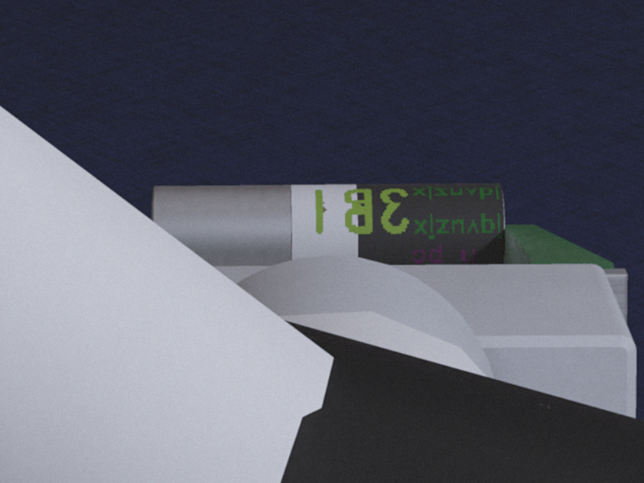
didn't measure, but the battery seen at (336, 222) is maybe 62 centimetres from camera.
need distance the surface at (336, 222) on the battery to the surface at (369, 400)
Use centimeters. 29.2 centimetres
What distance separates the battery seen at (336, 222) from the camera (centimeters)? 72.6 centimetres
